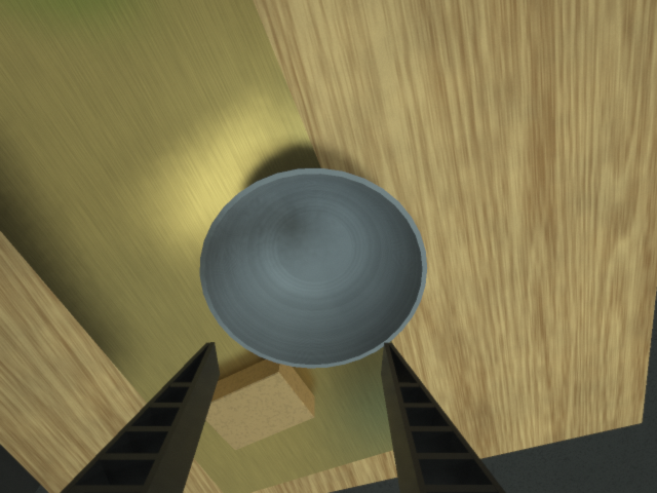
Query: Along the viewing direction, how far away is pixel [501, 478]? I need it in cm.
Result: ~179.9 centimeters
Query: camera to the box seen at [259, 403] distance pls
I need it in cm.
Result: ~29.7 centimeters
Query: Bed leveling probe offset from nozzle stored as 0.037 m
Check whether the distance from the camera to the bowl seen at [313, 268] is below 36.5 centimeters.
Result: yes
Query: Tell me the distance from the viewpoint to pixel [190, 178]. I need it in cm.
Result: ~24.3 centimeters
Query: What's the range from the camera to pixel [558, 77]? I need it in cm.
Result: ~22.6 centimeters
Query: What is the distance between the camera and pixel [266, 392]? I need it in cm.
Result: ~29.3 centimeters
